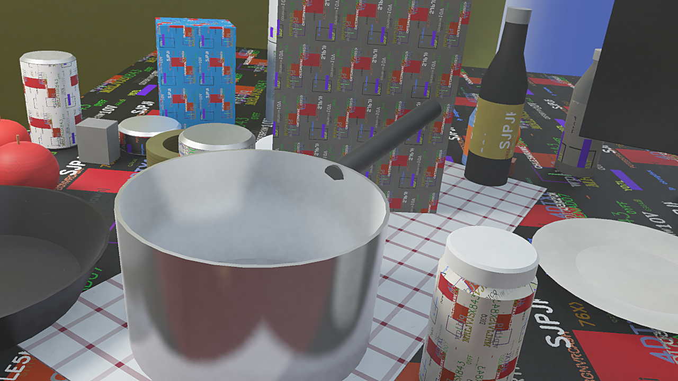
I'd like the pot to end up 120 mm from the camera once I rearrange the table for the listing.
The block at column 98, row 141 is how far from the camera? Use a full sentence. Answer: The camera sees the block at column 98, row 141 at a depth of 739 mm.
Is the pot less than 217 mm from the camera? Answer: No.
